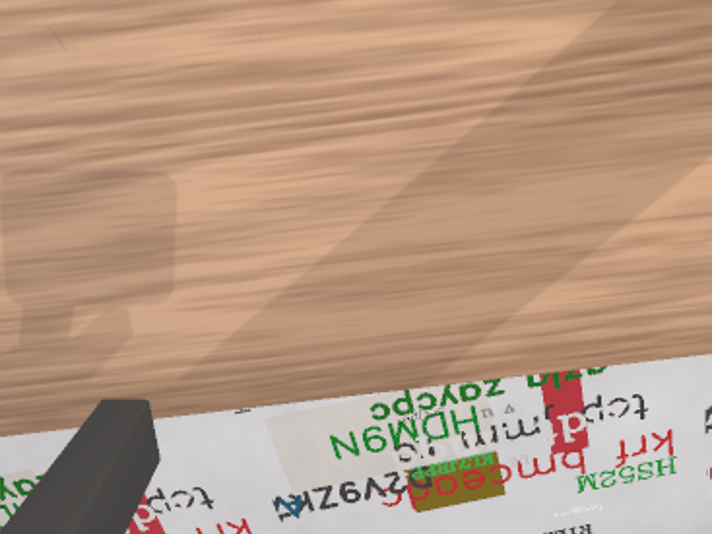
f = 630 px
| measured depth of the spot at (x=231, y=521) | 302 mm. |
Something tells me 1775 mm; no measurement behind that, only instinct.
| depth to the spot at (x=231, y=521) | 302 mm. |
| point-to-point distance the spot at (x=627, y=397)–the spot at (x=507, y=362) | 59 mm. |
